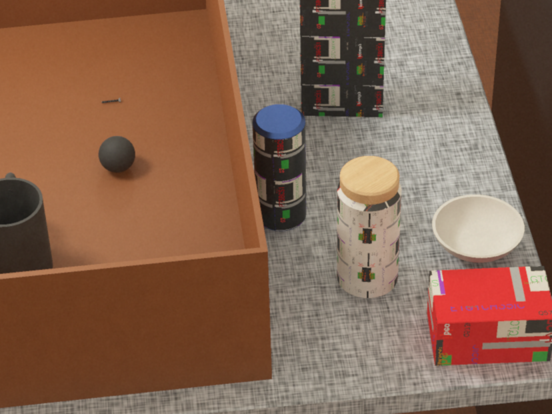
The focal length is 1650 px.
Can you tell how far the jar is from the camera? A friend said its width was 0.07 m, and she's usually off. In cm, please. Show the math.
Physical span ≈ 5.9 cm
Edge pixels: (337, 226), (399, 227)
Span in the image = √((399 − 337)² + (227 − 226)²) = 62 px
Depth = focal length × physical span ÷ span in the image = 1650 × 5.9 ÷ 62 = 157.0 cm
